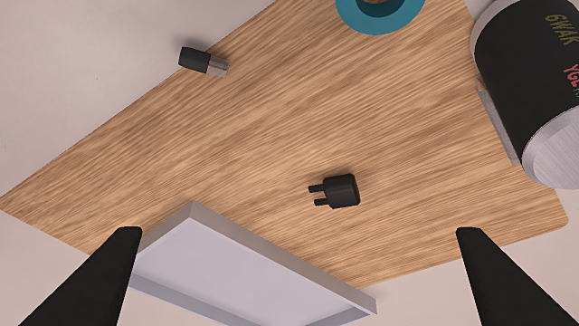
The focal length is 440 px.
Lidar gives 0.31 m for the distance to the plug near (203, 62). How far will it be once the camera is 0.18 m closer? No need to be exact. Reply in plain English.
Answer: It works out to 0.13 m.
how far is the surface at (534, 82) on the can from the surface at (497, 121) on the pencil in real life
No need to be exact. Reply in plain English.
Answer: A string stretched from the surface at (497, 121) on the pencil to the surface at (534, 82) on the can would measure 0.13 m.
